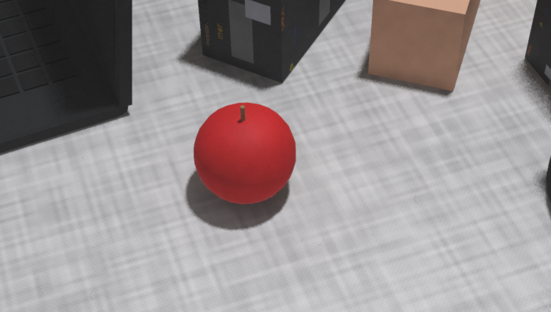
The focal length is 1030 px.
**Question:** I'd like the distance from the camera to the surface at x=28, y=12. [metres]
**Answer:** about 0.711 meters

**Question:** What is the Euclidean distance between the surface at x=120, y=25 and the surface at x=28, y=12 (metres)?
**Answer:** about 0.134 meters

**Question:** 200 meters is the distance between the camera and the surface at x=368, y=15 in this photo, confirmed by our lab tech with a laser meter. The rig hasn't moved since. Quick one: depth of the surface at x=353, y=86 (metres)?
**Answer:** about 0.674 meters

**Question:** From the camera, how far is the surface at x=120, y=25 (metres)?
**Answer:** about 0.606 meters

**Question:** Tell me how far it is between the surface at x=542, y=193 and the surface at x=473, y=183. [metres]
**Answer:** about 0.041 meters

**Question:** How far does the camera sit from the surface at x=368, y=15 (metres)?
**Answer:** It looks closer to 0.723 meters, so I'd double-check that 200 meters.

